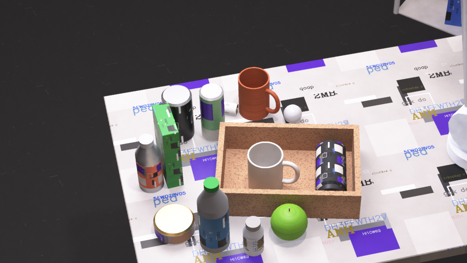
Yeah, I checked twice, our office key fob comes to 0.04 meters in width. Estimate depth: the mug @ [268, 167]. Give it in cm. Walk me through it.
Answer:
Actual span ~ 10.1 cm
Edges: (247, 165), (296, 165)
Apparent span = 296 - 247 = 49 px
Focal length ~ 1090 px
Distance = focal length * actual span / apparent span = 1090 * 10.1 / 49 = 224.7 cm
